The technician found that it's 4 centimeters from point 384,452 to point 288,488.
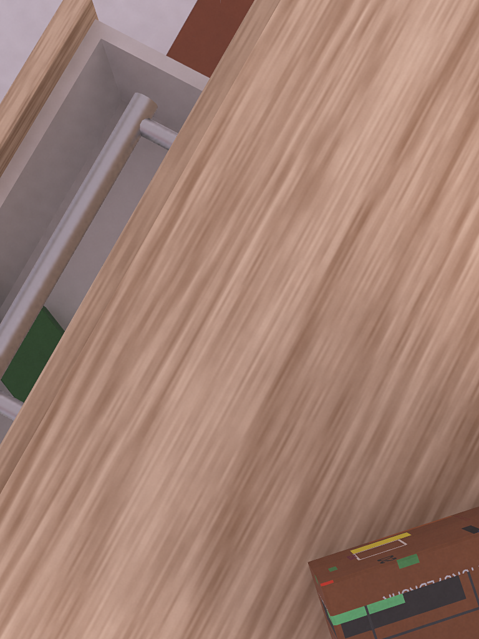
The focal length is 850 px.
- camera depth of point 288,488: 33.1 centimeters.
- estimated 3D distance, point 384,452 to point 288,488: 4 centimeters.
